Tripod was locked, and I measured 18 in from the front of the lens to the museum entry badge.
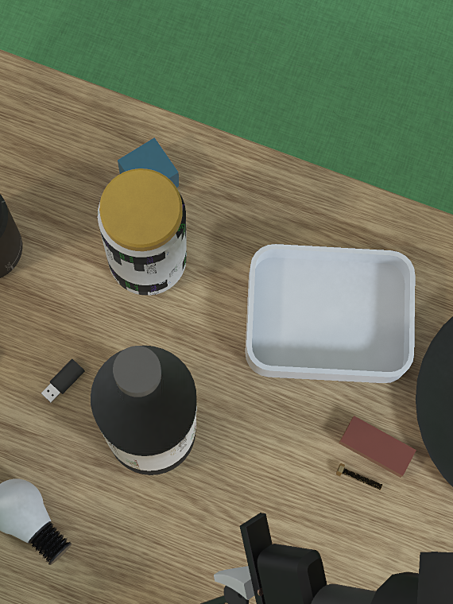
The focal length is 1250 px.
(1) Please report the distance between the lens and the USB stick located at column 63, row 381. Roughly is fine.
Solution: About 42 in.
